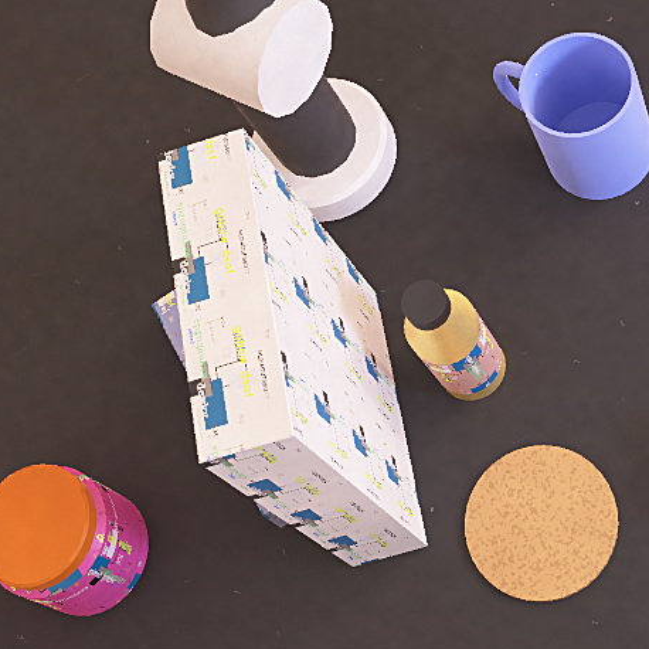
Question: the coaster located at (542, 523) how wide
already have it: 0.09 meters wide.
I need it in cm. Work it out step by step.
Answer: Physical span ≈ 9.0 cm (as stated)
There's nothing to calculate: the width is 9.0 cm.
